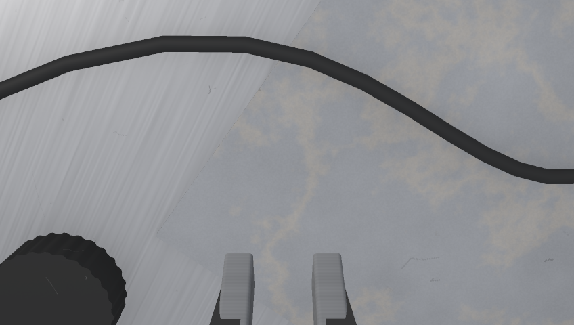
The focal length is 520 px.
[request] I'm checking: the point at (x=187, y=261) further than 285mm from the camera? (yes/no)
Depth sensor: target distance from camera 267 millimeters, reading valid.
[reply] No
